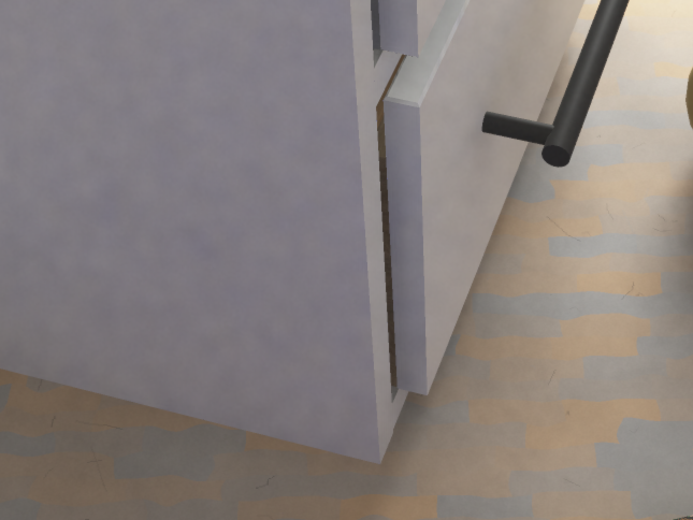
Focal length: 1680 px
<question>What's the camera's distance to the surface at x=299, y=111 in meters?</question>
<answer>0.511 meters</answer>
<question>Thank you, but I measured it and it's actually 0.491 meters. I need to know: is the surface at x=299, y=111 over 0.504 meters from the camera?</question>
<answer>no</answer>
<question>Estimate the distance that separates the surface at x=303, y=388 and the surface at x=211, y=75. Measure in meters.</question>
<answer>0.143 meters</answer>
